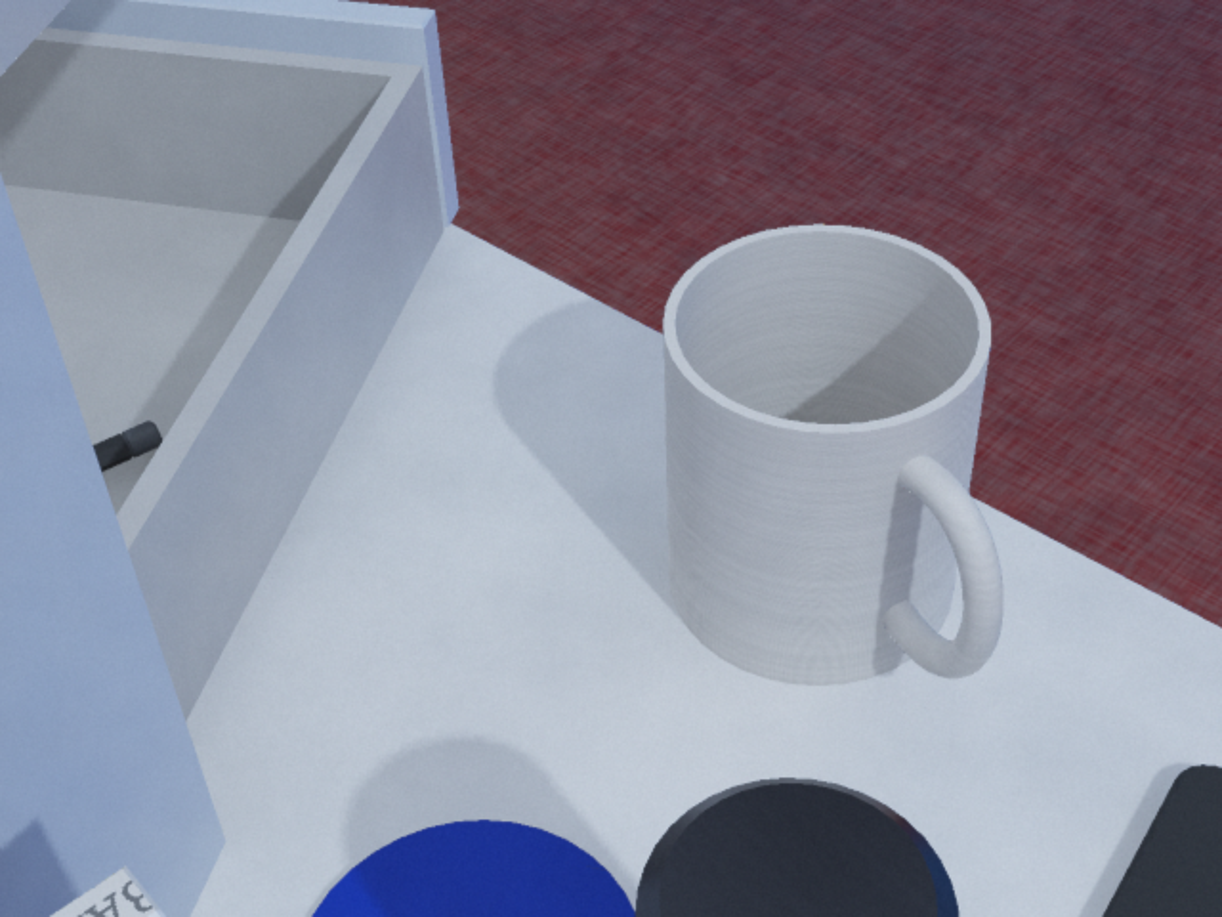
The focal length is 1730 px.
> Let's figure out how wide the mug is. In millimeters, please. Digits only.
80
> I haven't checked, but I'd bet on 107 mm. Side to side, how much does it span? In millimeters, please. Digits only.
80
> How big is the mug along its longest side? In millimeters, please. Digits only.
126
